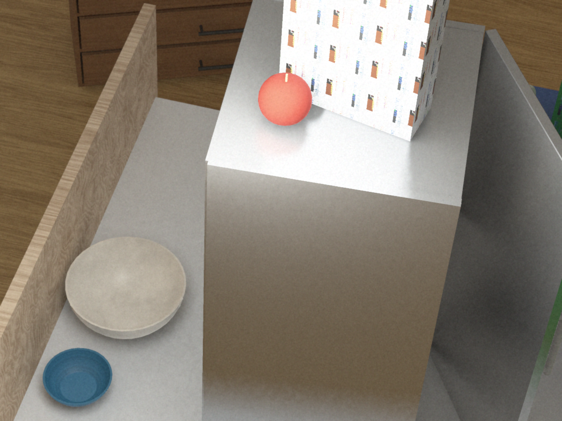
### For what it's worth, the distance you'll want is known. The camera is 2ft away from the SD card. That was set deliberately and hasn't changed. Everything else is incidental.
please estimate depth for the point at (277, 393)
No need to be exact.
6ft

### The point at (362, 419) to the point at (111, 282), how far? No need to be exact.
2ft

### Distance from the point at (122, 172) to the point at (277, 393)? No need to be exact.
2ft

